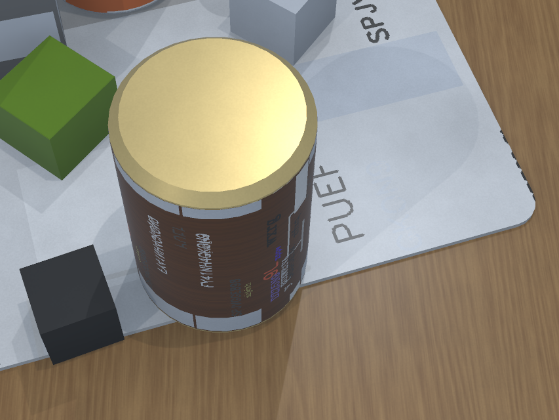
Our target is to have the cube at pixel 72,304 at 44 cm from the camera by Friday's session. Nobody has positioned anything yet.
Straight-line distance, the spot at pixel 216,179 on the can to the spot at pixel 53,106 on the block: 14 cm.
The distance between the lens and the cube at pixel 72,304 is 42 cm.
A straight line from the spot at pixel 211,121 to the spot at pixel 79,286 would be 10 cm long.
